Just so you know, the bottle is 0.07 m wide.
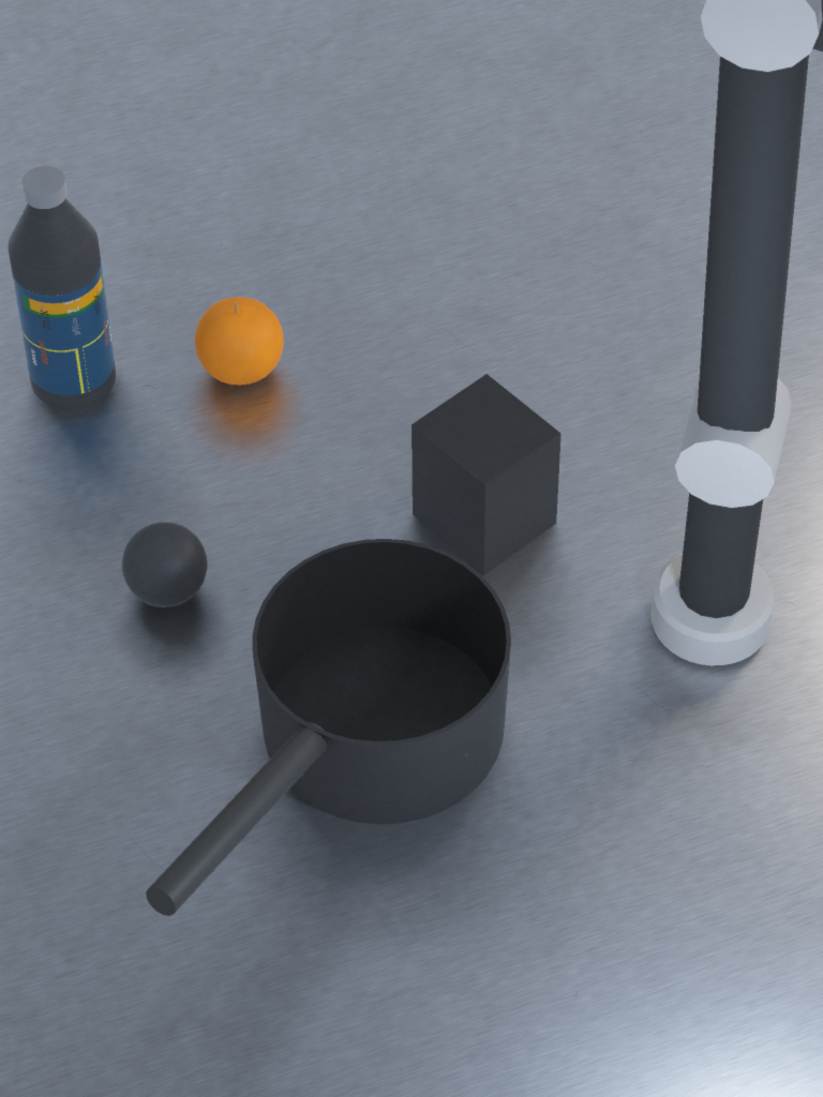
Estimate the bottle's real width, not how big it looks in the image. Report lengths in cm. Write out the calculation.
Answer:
Real size = 7.0 cm (as stated)
So the width is 7.0 cm.
